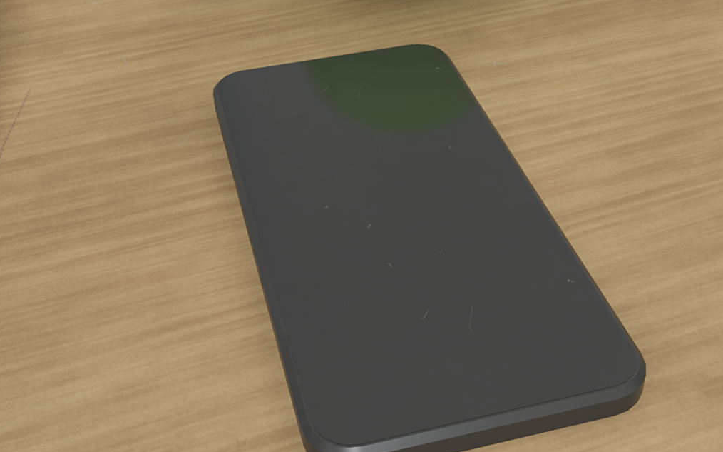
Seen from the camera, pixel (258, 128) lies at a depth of 27.7 centimetres.
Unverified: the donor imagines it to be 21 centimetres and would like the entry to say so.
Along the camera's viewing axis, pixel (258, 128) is 27.7 centimetres out.
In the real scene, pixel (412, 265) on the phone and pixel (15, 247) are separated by 10 centimetres, point to point.
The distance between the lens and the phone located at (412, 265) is 23.1 centimetres.
